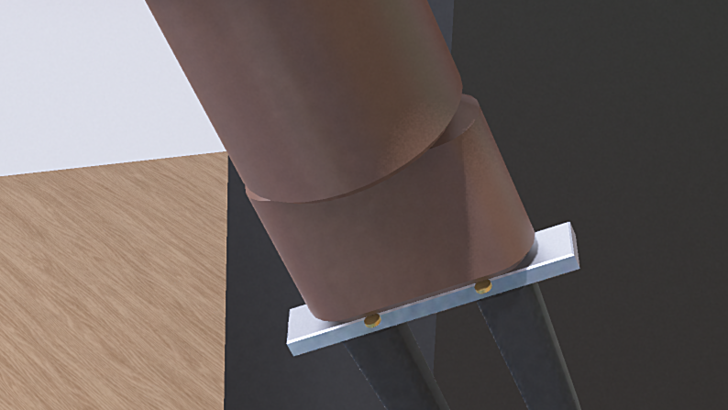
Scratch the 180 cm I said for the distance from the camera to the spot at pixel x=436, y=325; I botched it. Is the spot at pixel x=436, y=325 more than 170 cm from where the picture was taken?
no
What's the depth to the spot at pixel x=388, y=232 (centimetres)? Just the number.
50
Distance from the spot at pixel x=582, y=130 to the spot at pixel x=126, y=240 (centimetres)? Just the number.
329
